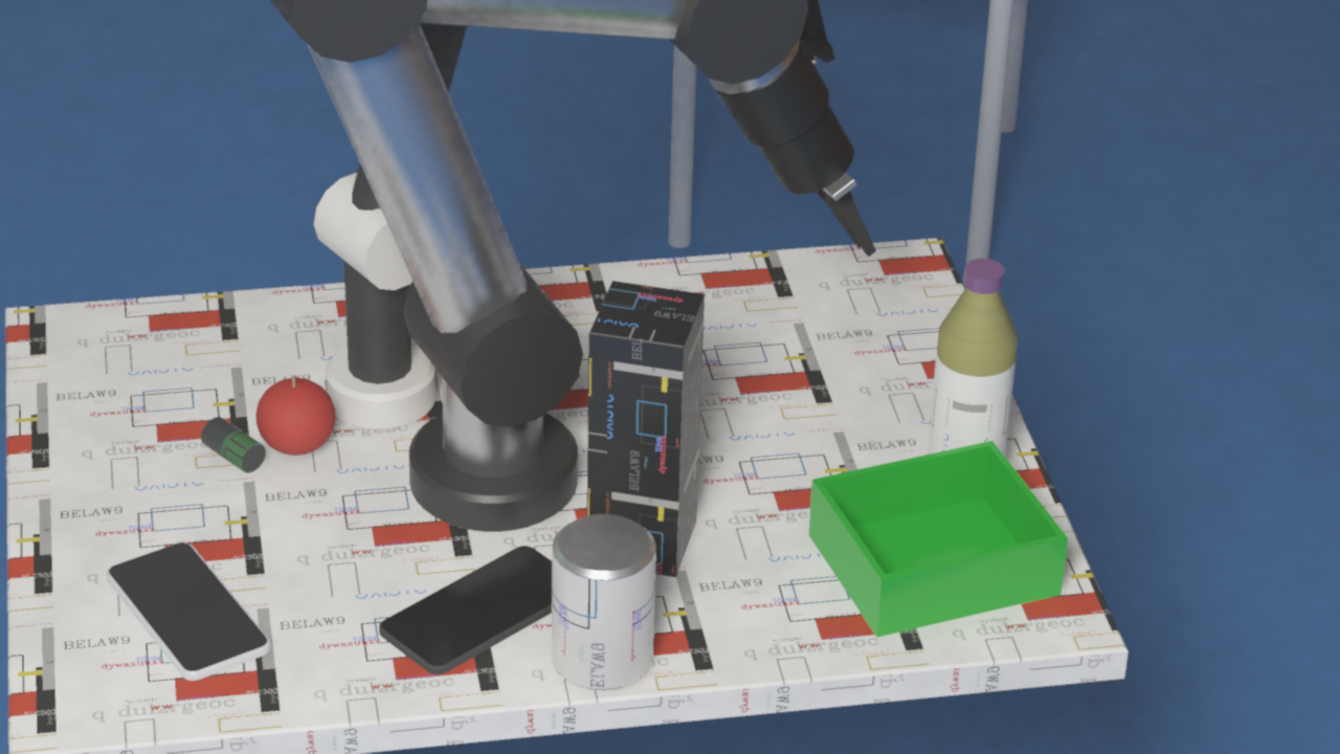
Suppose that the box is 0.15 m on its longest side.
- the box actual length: 0.15 m
